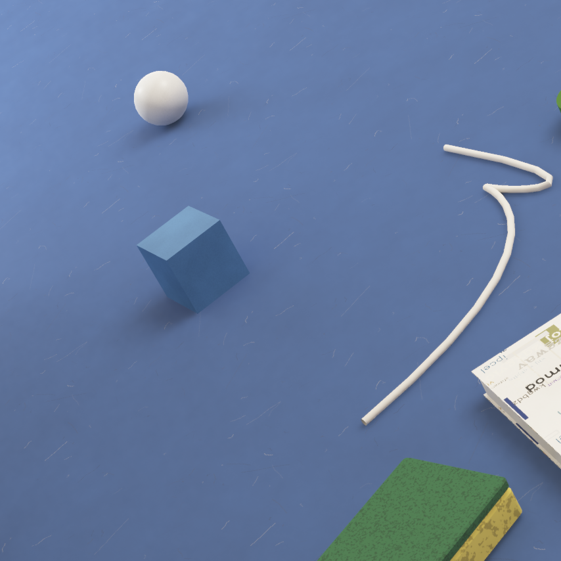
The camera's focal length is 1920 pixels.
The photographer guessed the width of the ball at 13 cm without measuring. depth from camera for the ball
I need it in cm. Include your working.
Physical span ≈ 4.2 cm
Endpoints: (134, 98), (188, 98)
Apparent span = 188 - 134 = 54 px
Distance from the camera = focal length × physical span / apparent span = 1920 × 4.2 / 54 = 149.3 cm
